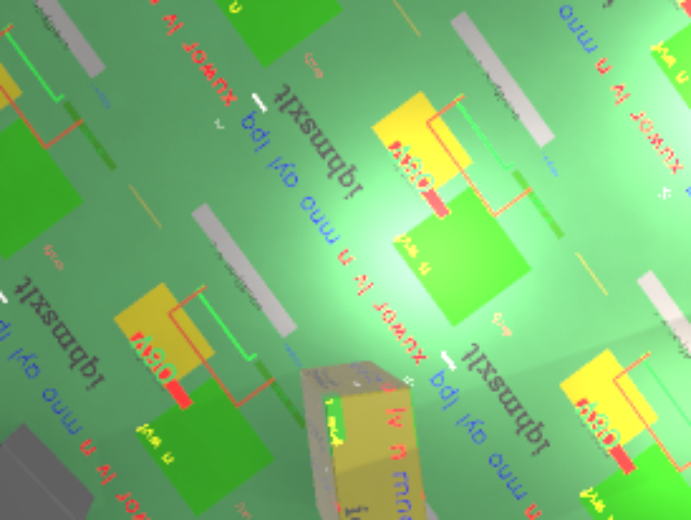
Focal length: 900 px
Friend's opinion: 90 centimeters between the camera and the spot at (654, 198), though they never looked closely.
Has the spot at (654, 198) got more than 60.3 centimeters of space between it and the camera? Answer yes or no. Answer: no
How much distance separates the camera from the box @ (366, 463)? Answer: 35.9 centimeters
